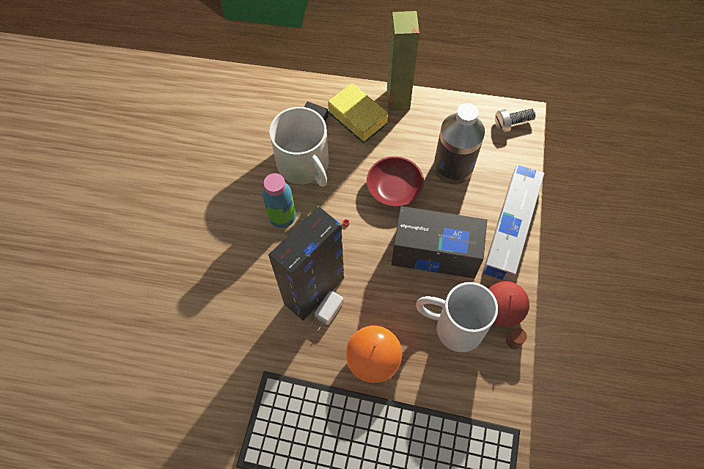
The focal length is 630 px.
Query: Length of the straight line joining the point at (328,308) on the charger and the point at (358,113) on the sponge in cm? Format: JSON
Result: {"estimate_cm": 33.7}
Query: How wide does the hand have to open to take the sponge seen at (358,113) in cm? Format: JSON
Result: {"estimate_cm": 6.4}
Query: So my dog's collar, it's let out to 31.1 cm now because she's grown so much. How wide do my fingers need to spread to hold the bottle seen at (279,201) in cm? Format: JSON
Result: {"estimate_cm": 4.1}
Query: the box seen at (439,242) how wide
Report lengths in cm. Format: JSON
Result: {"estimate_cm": 12.7}
